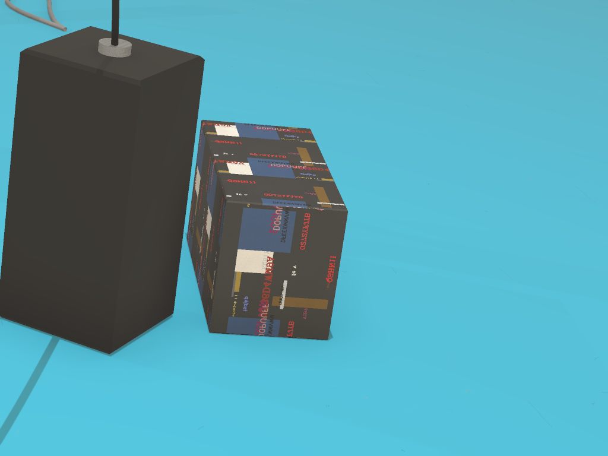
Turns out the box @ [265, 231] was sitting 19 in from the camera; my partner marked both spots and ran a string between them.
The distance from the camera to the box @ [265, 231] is 19 in.
